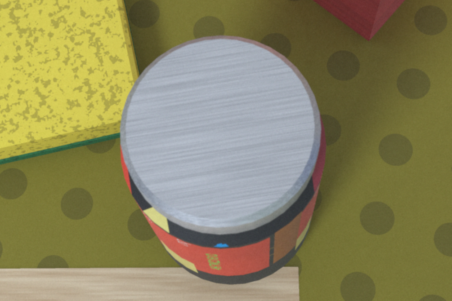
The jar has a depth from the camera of 27.2 cm.
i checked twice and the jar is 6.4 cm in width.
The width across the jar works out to 6.4 cm.
